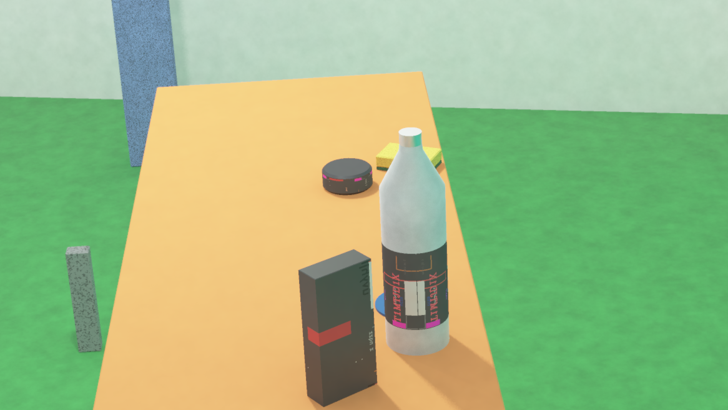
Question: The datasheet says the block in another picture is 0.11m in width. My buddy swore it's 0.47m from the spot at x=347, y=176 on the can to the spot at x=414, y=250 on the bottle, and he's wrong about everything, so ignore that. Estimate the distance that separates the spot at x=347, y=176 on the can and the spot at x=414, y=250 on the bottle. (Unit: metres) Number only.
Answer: 0.56

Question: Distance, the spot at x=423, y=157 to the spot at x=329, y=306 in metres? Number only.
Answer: 0.24

